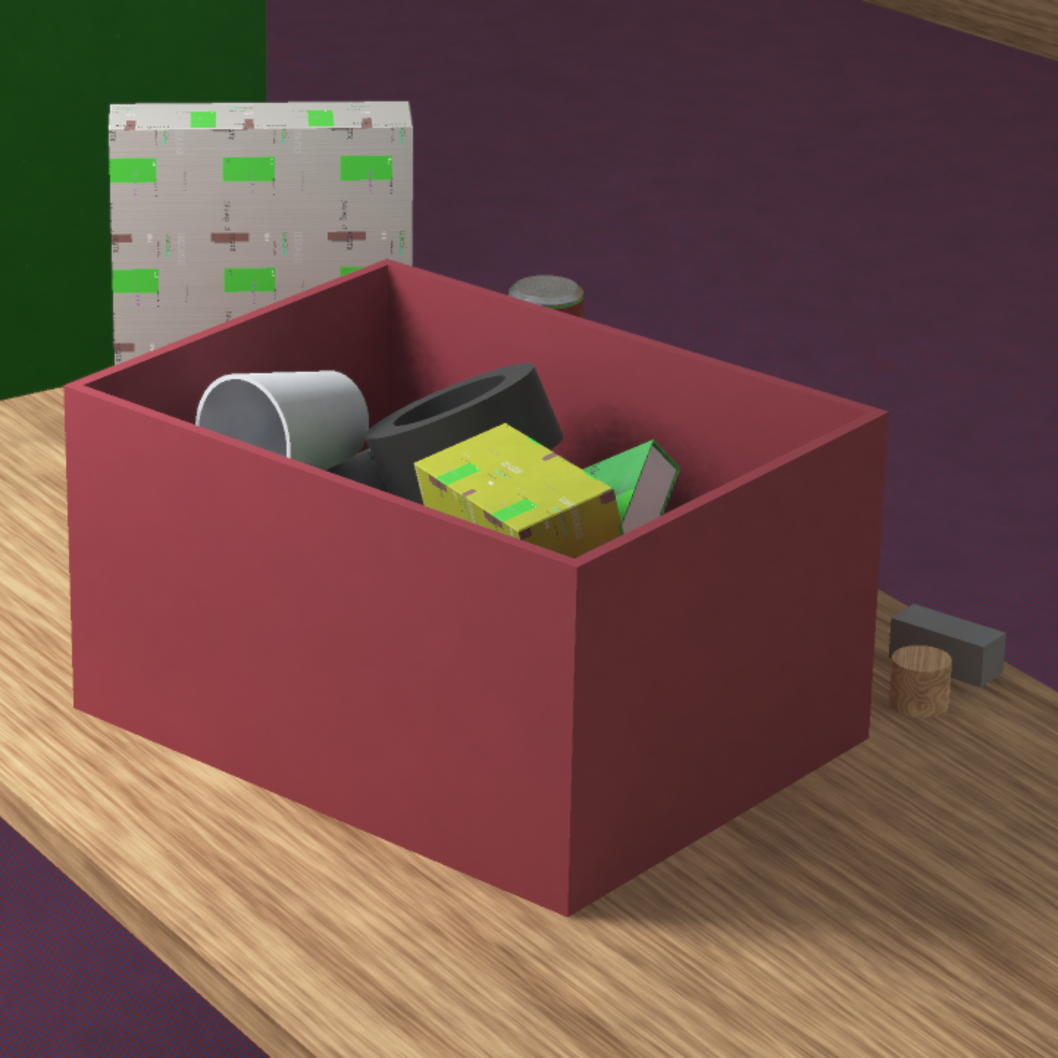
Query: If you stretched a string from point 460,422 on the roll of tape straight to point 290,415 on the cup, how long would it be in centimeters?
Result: Around 10 centimetres, point to point.
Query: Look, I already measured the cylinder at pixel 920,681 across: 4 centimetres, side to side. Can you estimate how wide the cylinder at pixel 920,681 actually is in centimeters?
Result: No need to estimate: it's 4 centimetres.
